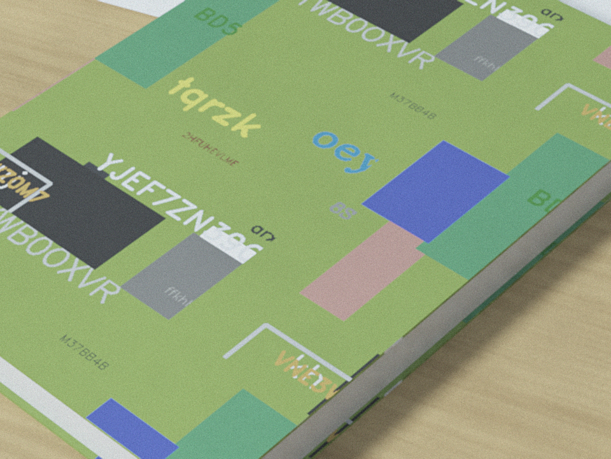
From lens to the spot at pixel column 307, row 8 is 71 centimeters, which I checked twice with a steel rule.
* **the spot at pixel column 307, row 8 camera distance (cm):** 71
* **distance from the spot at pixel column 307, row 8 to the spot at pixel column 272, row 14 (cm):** 1.4
